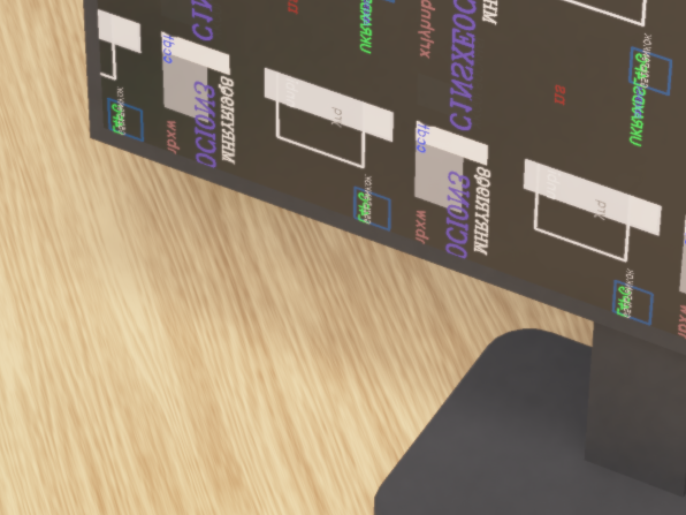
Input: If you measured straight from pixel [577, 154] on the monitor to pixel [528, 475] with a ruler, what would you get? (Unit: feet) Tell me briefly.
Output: They're about 0.7 feet apart.
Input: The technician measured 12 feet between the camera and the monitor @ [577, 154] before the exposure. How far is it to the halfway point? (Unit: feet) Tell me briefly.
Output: That would be 6 feet.
